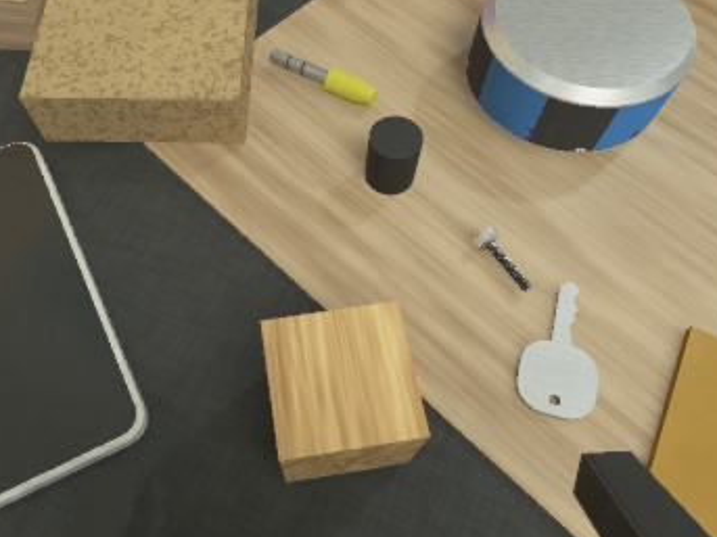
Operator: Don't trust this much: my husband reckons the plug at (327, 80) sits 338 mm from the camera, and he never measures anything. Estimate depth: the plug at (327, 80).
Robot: 260 mm.
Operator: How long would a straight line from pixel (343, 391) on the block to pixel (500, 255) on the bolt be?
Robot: 96 mm.
